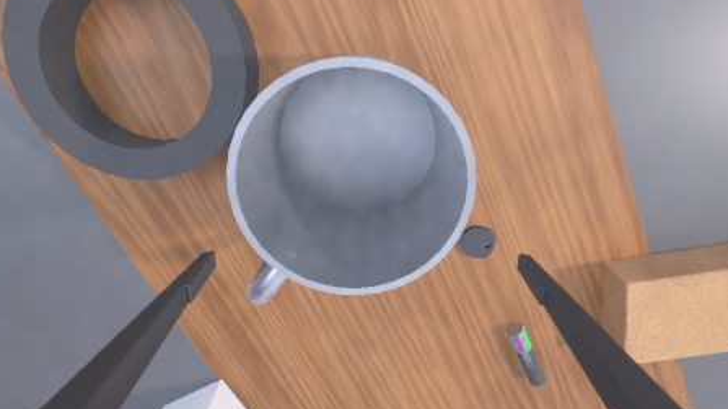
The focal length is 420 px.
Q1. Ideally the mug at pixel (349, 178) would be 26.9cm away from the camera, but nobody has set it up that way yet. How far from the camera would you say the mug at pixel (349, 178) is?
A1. 22.5cm

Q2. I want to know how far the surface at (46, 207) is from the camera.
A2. 23.9cm

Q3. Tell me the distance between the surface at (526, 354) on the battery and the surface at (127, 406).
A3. 26.4cm

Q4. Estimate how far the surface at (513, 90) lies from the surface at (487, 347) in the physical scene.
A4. 16.1cm

